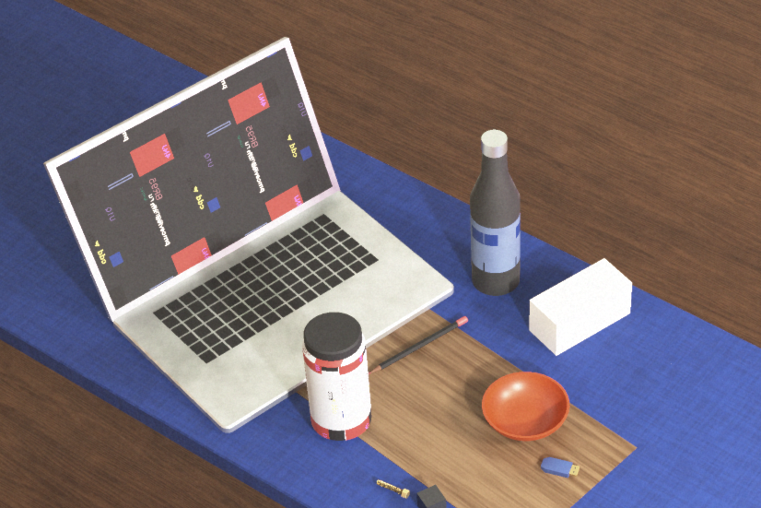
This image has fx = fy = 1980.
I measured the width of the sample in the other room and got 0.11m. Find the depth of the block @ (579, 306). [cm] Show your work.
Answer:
Real span ~ 7.3 cm
Endpoints: (565, 280), (595, 332)
Span in pixels = sqrt((595 - 565)**2 + (332 - 280)**2) = 60 px
Distance from the camera = focal length * real span / span in pixels = 1980 * 7.3 / 60 = 240.9 cm
